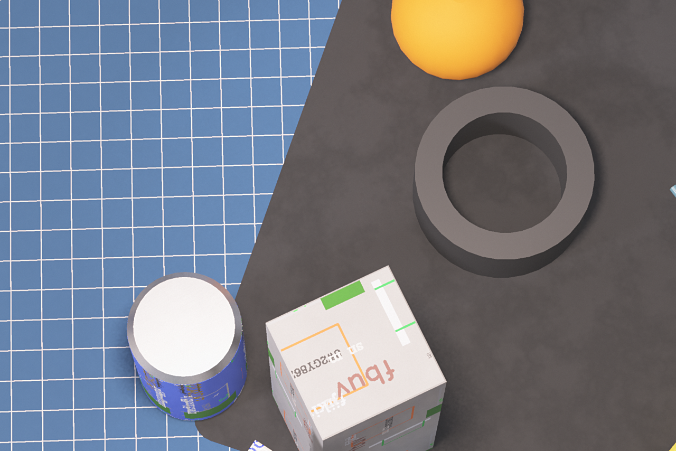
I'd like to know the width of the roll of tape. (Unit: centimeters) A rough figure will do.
approx. 11 centimeters

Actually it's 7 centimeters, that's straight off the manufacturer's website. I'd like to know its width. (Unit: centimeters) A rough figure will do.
7 centimeters

